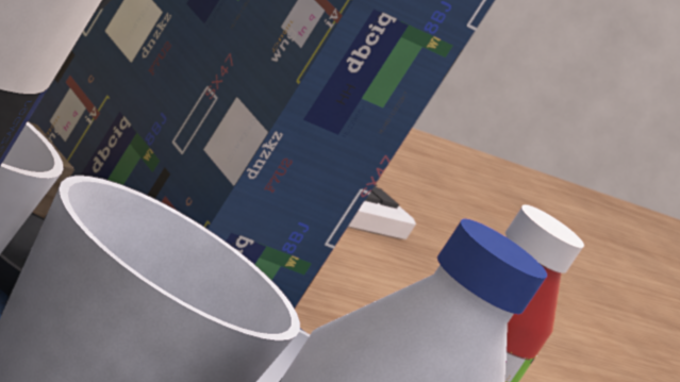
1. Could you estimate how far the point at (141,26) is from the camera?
~119.7 centimeters
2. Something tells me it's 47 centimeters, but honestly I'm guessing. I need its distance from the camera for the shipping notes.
~119.7 centimeters
